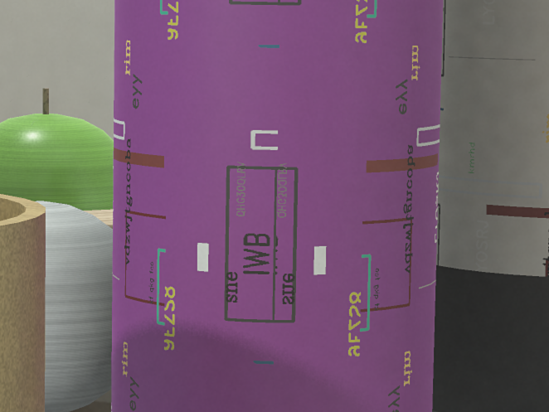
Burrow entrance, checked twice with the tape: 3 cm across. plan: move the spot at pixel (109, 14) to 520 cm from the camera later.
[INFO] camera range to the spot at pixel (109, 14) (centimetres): 386
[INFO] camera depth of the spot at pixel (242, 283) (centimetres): 38
